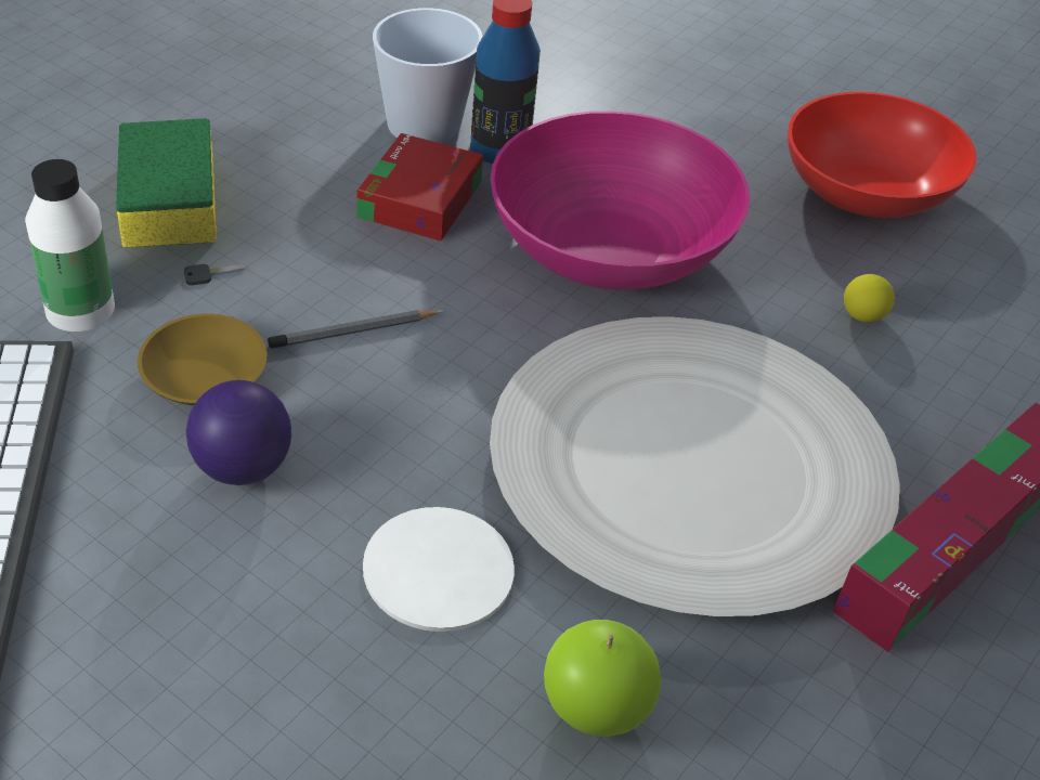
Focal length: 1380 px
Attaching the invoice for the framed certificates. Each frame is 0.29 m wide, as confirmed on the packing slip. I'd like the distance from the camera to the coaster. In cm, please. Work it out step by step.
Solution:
Real size ≈ 9.1 cm
Endpoints: (363, 569), (514, 569)
Apparent size = 514 - 363 = 151 px
Depth = focal length × real size / apparent size = 1380 × 9.1 / 151 = 83.2 cm
